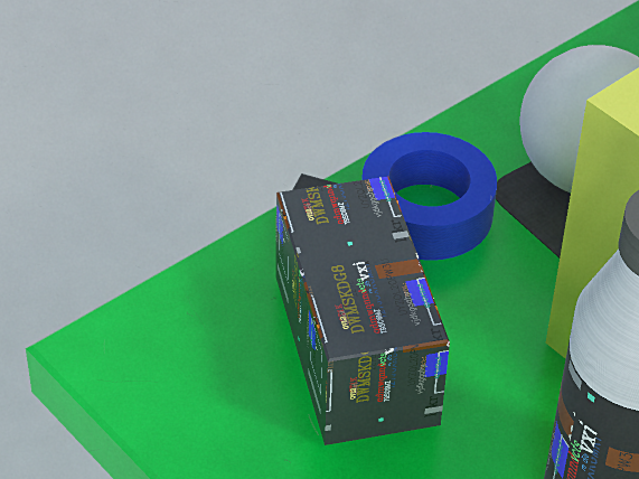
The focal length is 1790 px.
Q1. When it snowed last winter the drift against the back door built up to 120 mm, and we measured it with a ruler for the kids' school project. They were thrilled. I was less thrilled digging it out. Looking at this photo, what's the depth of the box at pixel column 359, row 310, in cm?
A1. approximately 61.3 centimeters

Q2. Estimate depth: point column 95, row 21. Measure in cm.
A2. approximately 174.1 centimeters

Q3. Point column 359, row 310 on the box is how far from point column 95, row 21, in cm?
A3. approximately 117.5 centimeters

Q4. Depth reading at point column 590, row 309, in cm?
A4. approximately 53.2 centimeters

